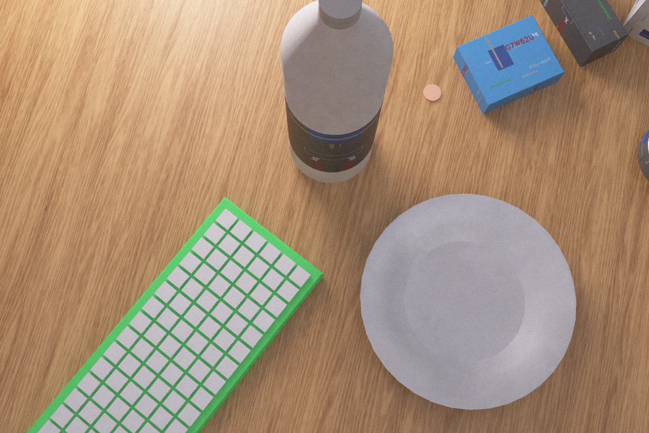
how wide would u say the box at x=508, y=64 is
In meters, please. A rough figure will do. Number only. 0.1
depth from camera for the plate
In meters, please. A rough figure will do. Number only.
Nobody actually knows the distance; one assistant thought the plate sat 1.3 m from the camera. 0.8
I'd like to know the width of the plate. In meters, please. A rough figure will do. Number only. 0.21
